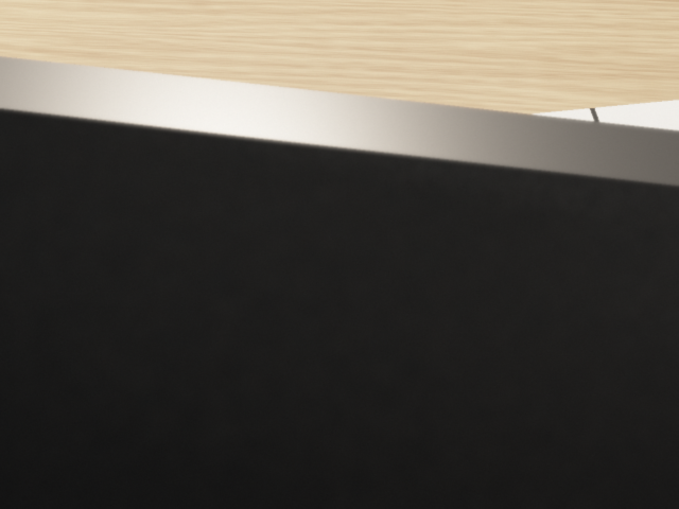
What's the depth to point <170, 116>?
13.3 centimeters from the camera.

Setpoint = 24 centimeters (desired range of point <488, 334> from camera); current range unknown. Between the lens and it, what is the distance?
15.2 centimeters, roughly.

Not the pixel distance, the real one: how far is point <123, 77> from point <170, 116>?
roughly 0.9 centimeters

